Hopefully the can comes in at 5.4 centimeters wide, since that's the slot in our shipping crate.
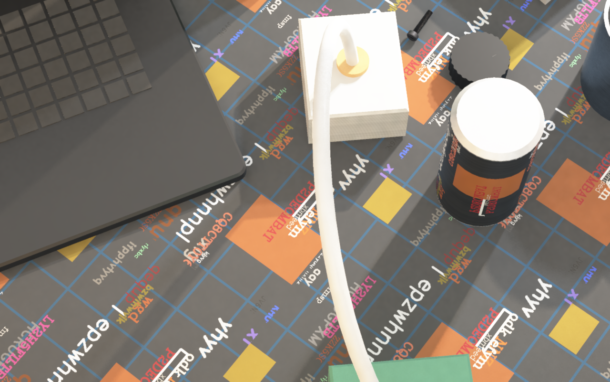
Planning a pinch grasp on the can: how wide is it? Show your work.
Distance from the camera ≈ 95.7 cm
Edges: (444, 143), (533, 161)
Apparent size = √((533 - 444)² + (161 - 143)²) = 91 px
Focal length ≈ 1340 px
True size = distance from the camera × apparent size / focal length = 95.7 × 91 / 1340 = 6.5 cm
